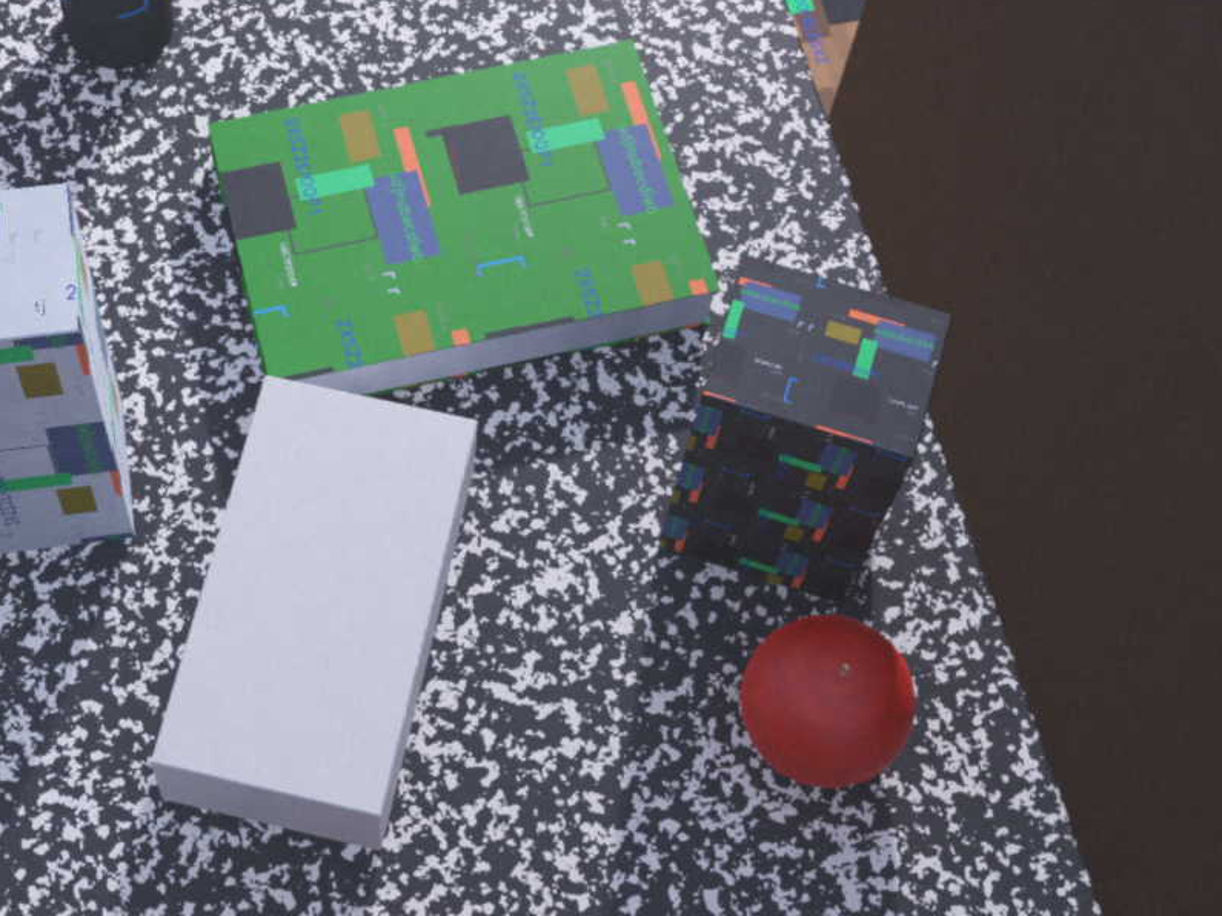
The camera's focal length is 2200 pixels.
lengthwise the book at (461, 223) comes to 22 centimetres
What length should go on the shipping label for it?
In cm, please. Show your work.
Physical size = 22.0 cm, as given
No estimate is needed, so the answer is 22.0 cm.
